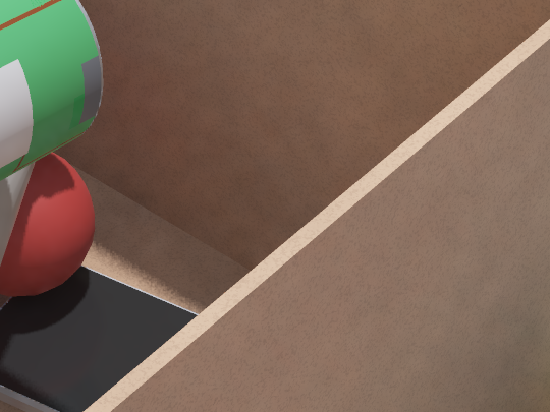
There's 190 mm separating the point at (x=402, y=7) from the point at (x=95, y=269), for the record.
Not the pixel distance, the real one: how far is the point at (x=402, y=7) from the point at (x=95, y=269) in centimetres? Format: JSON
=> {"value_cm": 19}
